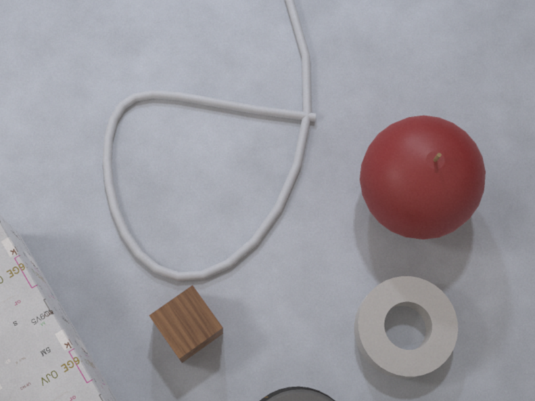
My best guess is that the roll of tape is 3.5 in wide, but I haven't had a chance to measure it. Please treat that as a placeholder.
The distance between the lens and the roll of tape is 22.4 in.
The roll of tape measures 2.7 in across.
